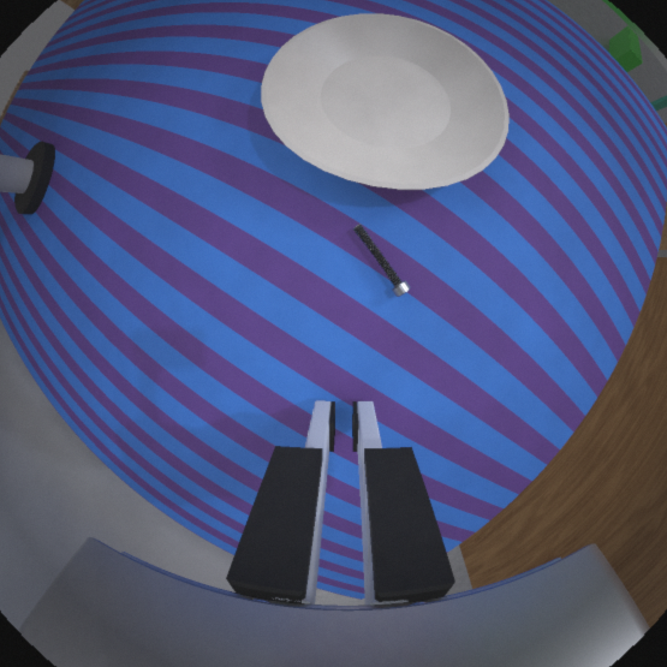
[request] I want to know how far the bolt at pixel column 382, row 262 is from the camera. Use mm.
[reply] 137 millimetres.
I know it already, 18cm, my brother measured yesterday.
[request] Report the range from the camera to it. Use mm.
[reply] 180 millimetres.
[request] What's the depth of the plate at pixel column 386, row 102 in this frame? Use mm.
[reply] 154 millimetres.
